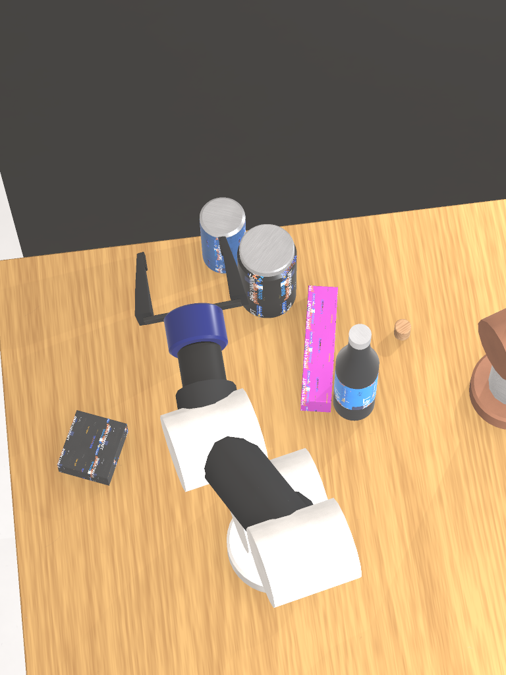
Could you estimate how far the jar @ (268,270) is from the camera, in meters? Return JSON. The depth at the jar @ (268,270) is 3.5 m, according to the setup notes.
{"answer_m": 3.5}
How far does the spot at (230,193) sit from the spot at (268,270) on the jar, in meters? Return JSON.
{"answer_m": 1.1}
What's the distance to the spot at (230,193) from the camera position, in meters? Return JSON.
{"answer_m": 4.6}
